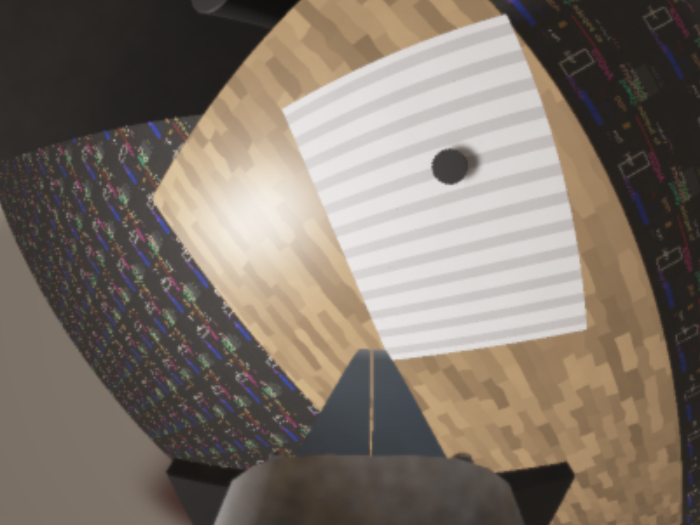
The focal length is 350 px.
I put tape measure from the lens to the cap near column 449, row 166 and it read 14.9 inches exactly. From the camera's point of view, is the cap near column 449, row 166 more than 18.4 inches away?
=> Nope
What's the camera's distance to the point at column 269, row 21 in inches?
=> 19.7
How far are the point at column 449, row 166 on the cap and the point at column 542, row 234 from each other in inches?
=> 5.5
